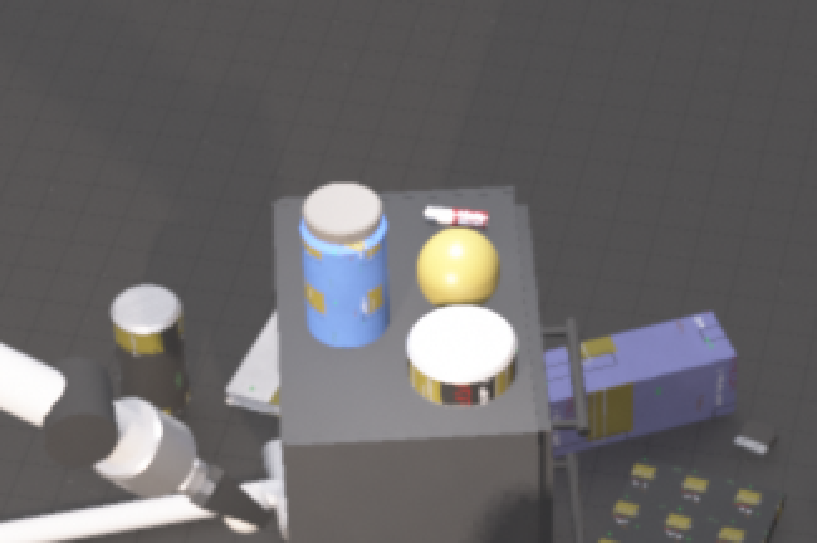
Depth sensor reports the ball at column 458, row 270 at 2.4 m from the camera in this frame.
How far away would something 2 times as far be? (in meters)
4.8 m
